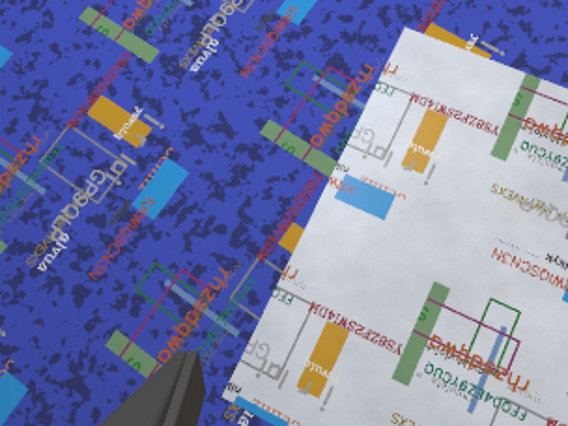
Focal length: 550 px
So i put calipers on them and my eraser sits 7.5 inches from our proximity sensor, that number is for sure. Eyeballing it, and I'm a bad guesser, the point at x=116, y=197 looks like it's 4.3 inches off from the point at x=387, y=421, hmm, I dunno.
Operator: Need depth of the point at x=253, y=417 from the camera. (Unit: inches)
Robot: 14.7 inches.
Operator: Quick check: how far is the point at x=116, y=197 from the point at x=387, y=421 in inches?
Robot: 9.8 inches.
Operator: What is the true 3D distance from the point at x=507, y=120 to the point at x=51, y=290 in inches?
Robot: 13.7 inches.
